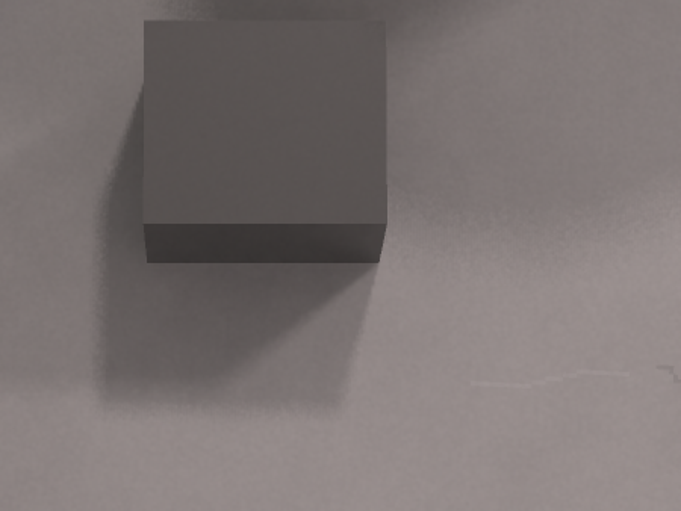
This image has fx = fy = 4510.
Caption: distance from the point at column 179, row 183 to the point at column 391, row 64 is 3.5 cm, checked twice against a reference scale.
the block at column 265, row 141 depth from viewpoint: 42.8 cm
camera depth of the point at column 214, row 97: 42.9 cm
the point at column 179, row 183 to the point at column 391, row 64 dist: 3.5 cm
